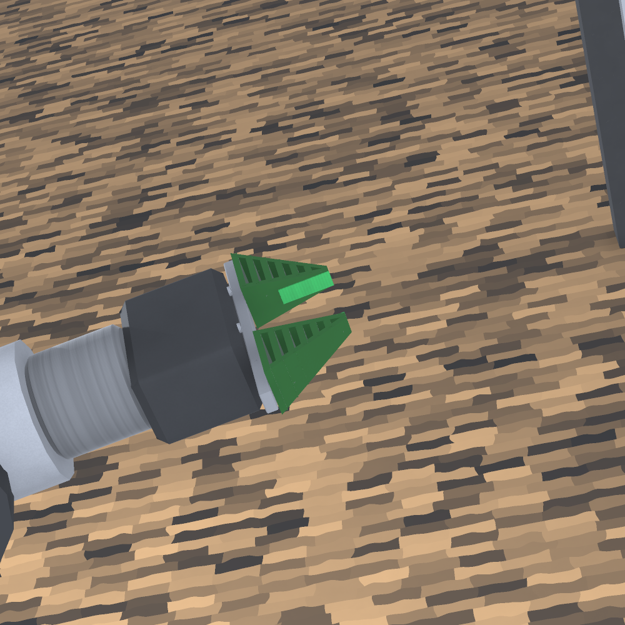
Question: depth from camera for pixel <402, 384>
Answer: 97.3 inches

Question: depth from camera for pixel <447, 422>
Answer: 93.1 inches

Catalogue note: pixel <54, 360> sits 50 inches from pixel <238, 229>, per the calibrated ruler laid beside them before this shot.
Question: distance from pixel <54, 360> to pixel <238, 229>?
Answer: 50 inches

